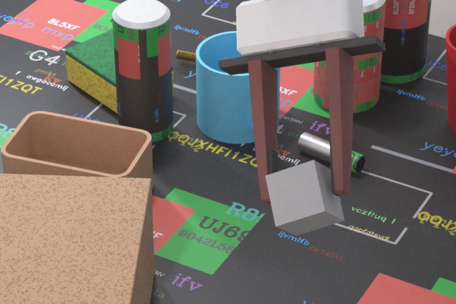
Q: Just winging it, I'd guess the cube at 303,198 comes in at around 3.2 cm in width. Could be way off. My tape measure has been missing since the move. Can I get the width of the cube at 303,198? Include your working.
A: Depth ≈ 93.6 cm
Edges: (272, 208), (330, 189)
Span in pixels = √((330 − 272)² + (208 − 189)²) = 61 px
Focal length ≈ 1450 px
Physical span = depth × span in pixels / focal length = 93.6 × 61 / 1450 = 3.9 cm
